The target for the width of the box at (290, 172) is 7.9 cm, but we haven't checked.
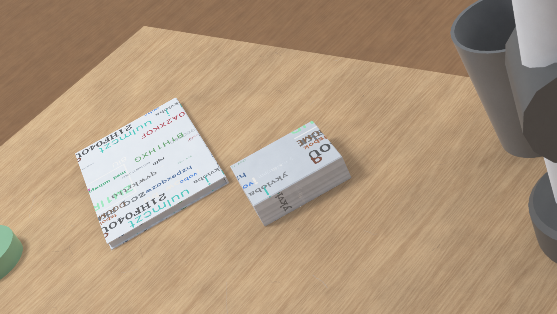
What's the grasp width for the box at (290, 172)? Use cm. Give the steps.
Depth ≈ 78.7 cm
Edges: (247, 196), (334, 147)
Apparent span = √((334 − 247)² + (196 − 147)²) = 100 px
Focal length ≈ 910 px
True span = depth × apparent span ÷ focal length = 78.7 × 100 ÷ 910 = 8.6 cm
